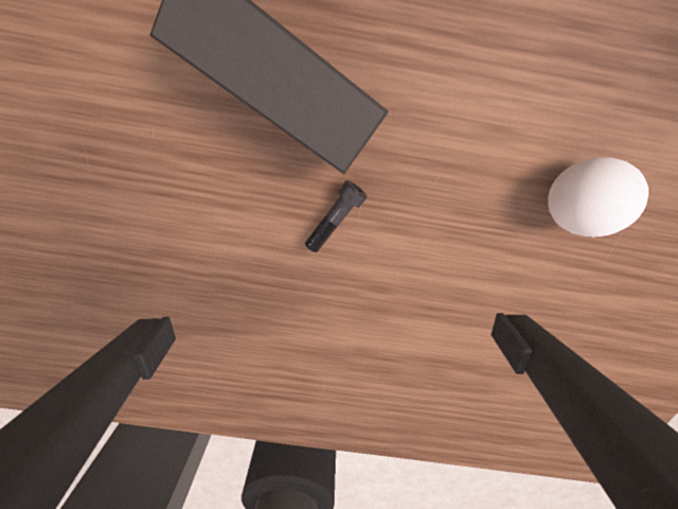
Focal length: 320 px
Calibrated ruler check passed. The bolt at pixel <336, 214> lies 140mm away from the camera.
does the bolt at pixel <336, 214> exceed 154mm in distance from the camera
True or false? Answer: false
